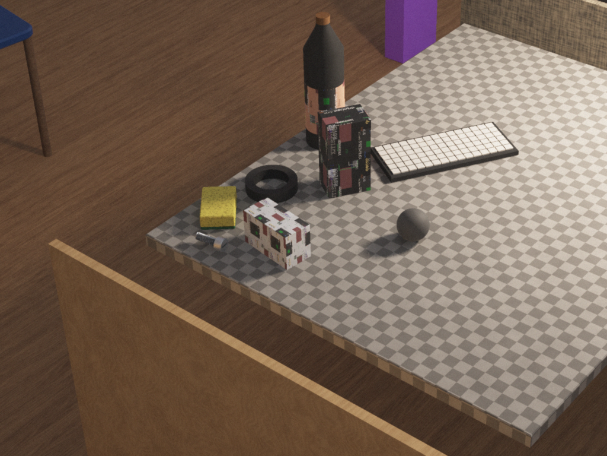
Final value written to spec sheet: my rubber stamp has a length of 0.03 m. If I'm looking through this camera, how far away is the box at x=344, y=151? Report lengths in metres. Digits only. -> 2.62
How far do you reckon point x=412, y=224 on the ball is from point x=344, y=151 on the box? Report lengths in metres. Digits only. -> 0.23
